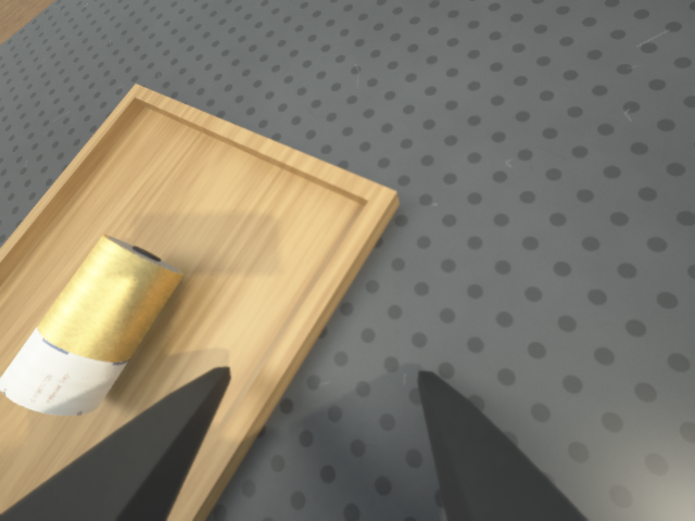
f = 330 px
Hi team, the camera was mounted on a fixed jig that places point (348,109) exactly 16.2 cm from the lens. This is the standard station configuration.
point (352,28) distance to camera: 18 cm
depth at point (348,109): 16.2 cm
